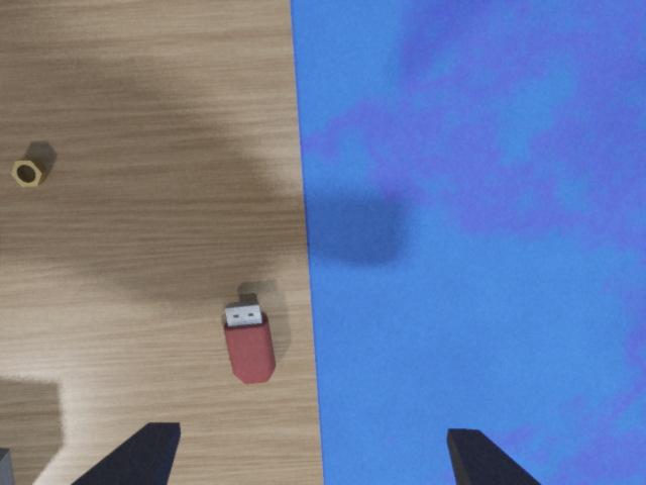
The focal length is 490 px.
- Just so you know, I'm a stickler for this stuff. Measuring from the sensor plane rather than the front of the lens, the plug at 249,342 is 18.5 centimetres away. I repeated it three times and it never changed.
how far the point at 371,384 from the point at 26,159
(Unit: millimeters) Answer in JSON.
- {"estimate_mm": 154}
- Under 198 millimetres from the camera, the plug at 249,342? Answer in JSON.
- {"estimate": true}
